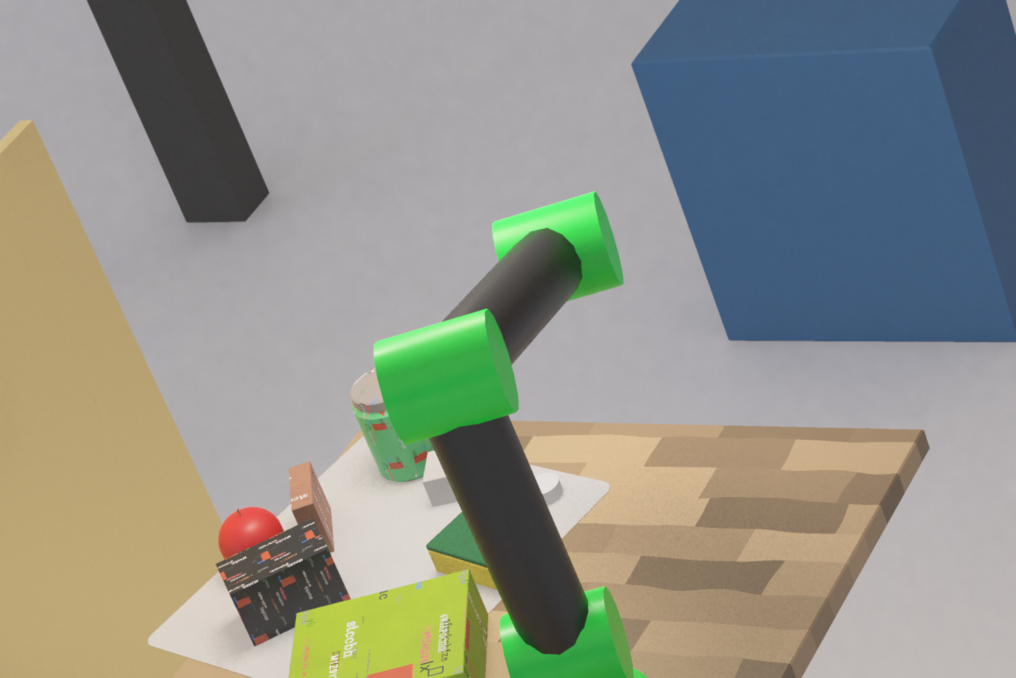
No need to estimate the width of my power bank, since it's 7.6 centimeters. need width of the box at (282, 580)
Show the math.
Distance ≈ 353.9 cm
Endpoints: (235, 605), (332, 559)
Size in the image = √((332 - 235)² + (605 - 559)²) = 107 px
Focal length ≈ 3220 px
Actual size = distance × size in the image / focal length = 353.9 × 107 / 3220 = 11.8 cm
